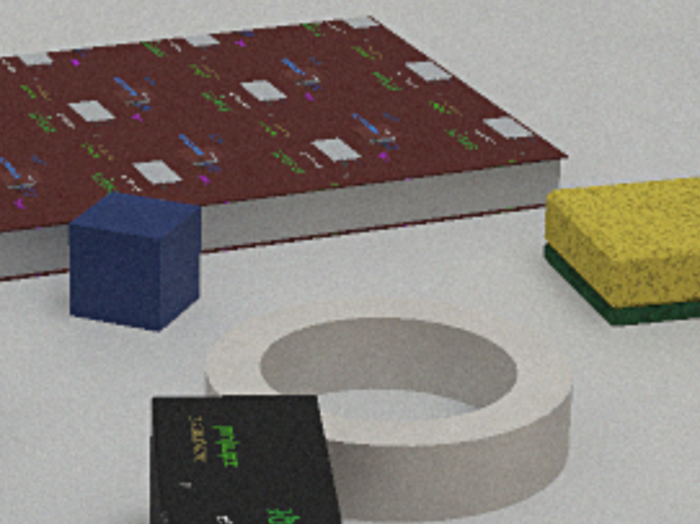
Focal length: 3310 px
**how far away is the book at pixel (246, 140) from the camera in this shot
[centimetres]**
117

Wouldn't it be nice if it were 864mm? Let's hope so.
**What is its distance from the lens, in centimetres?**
117

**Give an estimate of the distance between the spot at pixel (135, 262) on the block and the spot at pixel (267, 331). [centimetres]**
7.1

